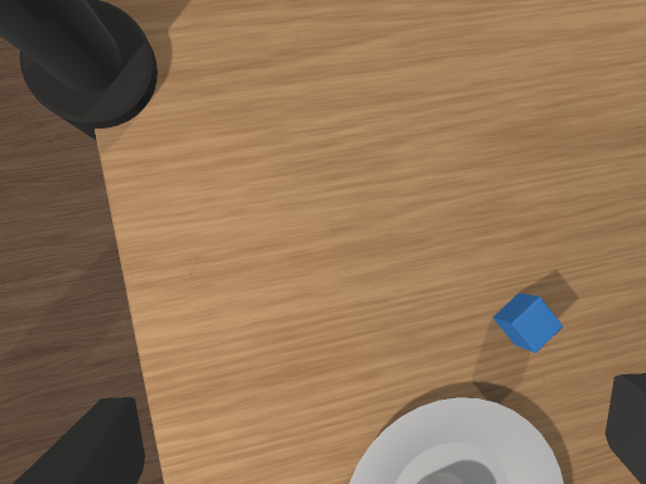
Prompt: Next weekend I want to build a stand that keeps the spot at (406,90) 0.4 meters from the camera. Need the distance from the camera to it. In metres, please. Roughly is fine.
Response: 0.38 meters

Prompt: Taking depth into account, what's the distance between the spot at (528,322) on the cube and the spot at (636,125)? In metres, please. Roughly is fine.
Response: 0.22 meters

